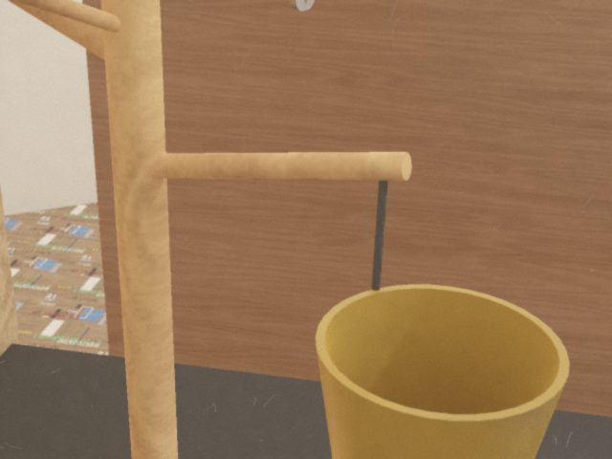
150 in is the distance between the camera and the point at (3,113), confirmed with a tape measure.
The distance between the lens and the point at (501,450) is 12.7 in.
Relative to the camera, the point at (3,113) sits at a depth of 150 in.
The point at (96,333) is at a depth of 120.9 in.
